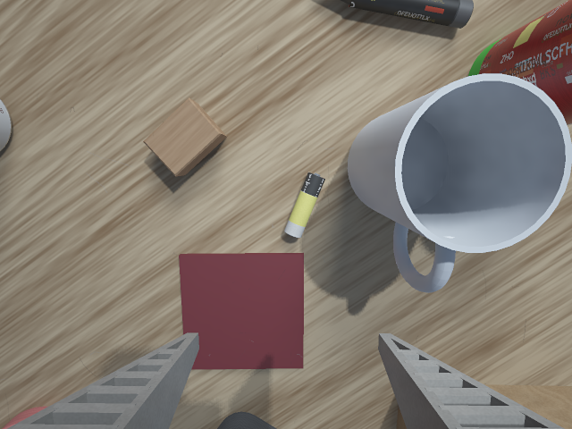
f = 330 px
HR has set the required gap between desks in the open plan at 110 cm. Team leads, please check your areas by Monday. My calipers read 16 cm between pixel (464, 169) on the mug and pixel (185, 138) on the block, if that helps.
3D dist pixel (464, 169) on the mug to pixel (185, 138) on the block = 16 cm
